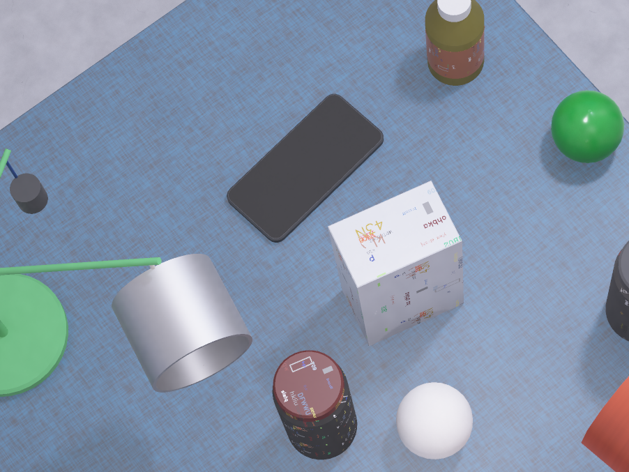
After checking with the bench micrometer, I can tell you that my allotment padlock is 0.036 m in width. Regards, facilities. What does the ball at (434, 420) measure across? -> 0.07 m, roughly.
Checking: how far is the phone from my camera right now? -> Maybe 1.62 m.
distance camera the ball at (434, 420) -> Roughly 1.47 m from the viewpoint.
